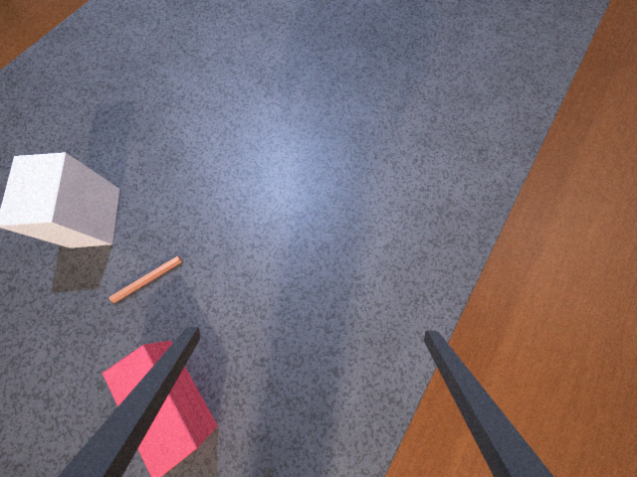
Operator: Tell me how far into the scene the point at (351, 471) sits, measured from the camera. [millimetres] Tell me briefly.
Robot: Roughly 232 mm.
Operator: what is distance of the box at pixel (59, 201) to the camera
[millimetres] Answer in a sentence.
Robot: It's about 228 mm away.
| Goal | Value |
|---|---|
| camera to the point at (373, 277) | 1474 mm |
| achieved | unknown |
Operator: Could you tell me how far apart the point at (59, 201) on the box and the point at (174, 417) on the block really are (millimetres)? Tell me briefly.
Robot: Close to 200 mm.
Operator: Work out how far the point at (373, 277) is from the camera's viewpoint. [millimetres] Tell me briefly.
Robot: Estimated at 279 mm.
